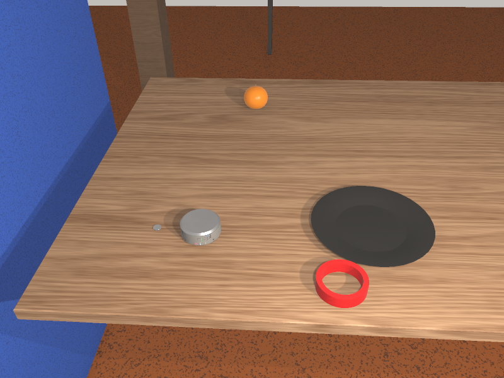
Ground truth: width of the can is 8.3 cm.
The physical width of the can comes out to 8.3 cm.
